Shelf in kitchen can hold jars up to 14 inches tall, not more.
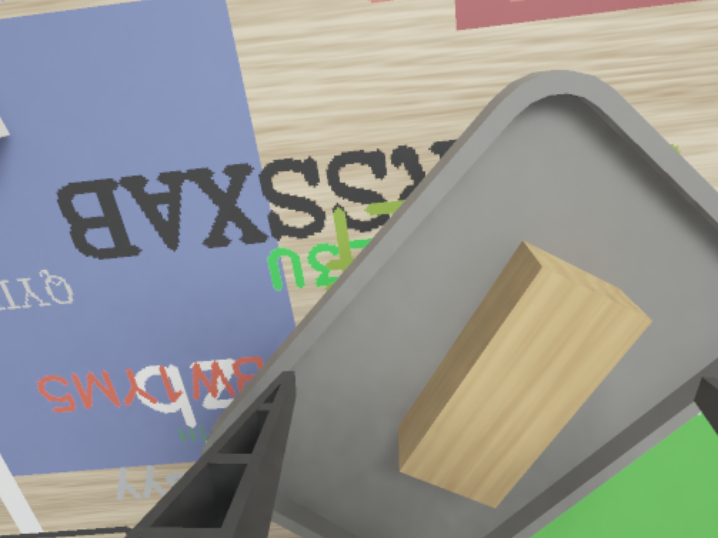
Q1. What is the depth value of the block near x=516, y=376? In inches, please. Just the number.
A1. 5.3

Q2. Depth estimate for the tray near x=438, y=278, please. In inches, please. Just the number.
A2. 5.7

